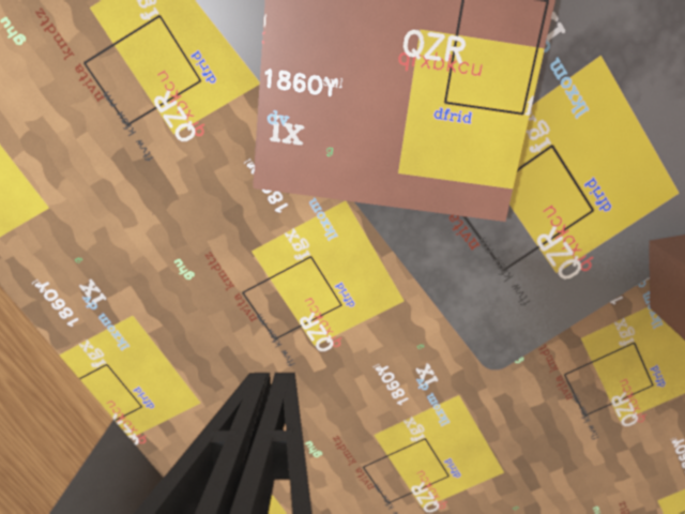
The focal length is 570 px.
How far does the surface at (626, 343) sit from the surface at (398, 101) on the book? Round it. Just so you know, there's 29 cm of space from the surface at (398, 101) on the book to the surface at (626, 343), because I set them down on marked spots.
It comes to 29 cm.
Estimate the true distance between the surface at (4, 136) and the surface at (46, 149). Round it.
3 cm
